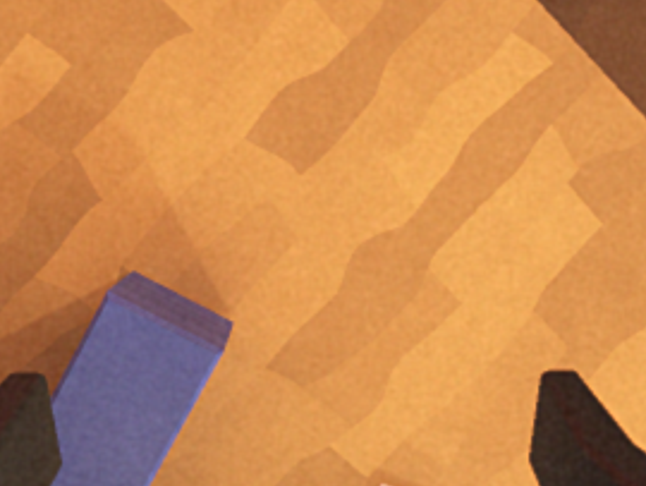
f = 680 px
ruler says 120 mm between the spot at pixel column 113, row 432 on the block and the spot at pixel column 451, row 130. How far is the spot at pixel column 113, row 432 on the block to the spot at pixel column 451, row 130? 120 mm, going by the figure you gave.
